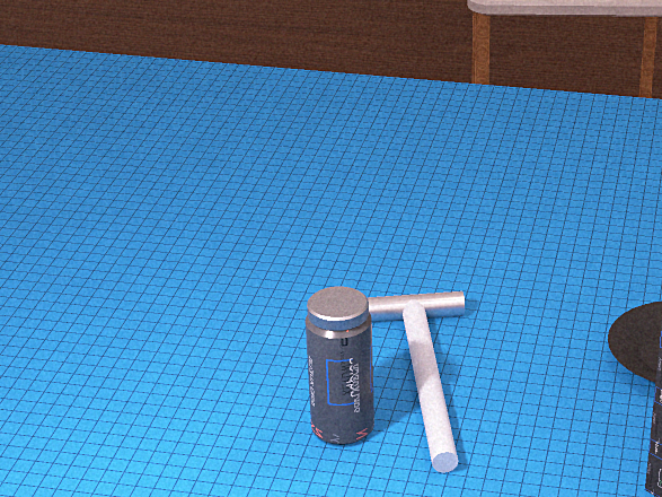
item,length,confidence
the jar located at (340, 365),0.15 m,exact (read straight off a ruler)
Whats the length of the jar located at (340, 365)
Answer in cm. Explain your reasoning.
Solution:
Physical size = 15.0 cm (from the question)
No estimate is needed, so the answer is 15.0 cm.
